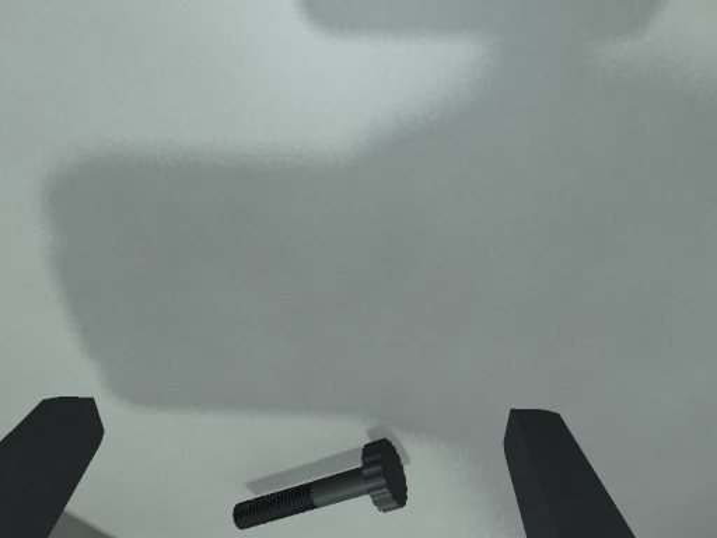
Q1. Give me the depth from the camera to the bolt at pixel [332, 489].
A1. 10.9 centimetres

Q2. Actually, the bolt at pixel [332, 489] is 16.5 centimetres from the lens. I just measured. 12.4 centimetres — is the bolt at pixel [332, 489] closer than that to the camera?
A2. No

